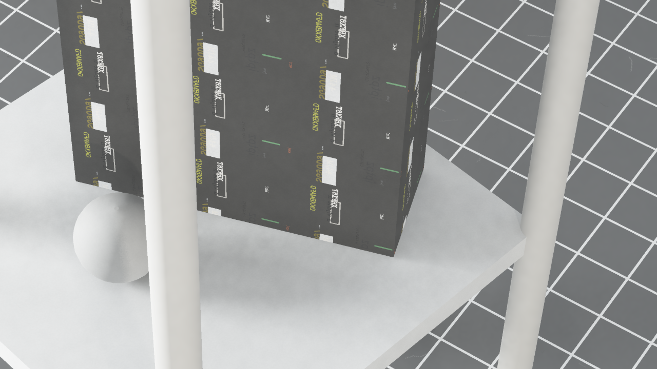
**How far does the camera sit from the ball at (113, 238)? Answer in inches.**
35.4 inches

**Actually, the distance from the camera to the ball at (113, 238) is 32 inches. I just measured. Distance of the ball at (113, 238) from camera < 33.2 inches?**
Yes

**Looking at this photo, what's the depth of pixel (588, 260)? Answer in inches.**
48.9 inches

